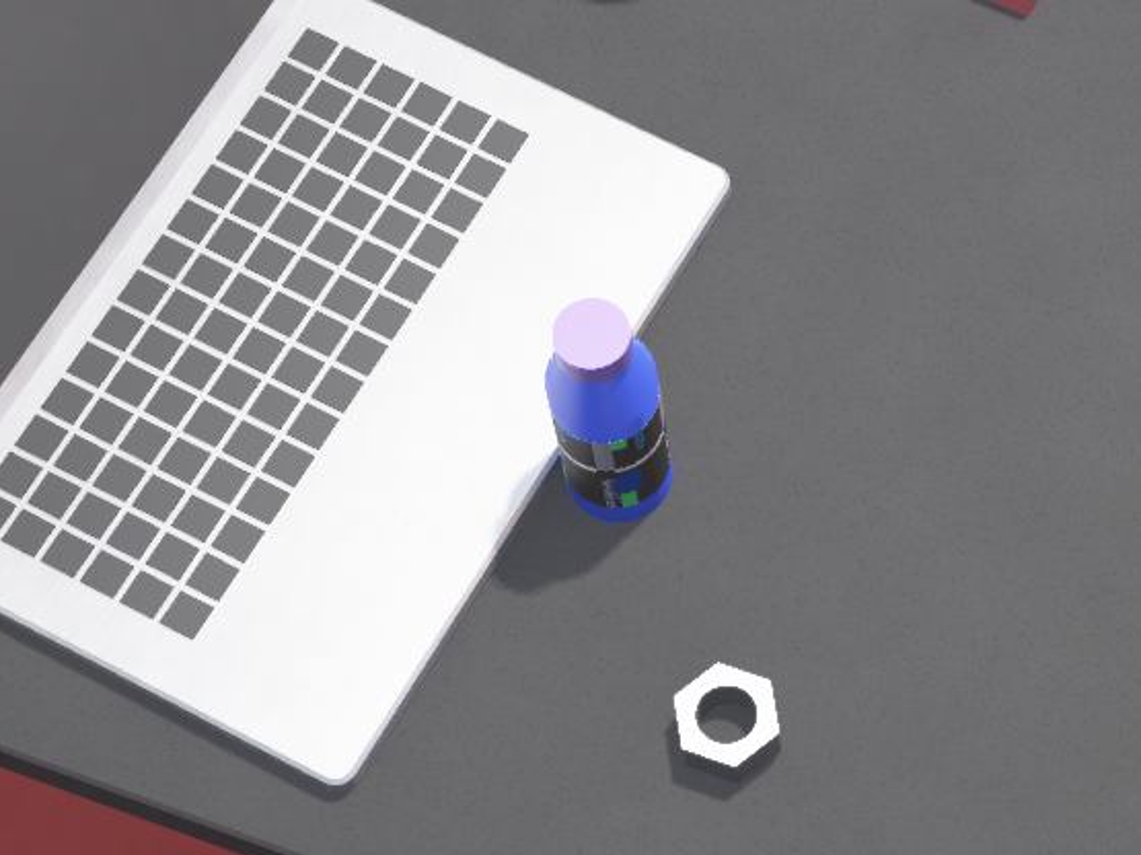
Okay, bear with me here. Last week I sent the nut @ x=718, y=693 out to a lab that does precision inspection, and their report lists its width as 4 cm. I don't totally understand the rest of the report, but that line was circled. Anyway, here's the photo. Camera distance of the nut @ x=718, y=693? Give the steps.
Actual size ≈ 4.0 cm (from the question)
Edge pixels: (681, 730), (777, 715)
Size in pixels = √((777 - 681)² + (730 - 715)²) = 97 px
Focal length ≈ 3410 px
Distance from the camera = focal length · actual size / size in pixels = 3410 · 4.0 / 97 = 140.6 cm
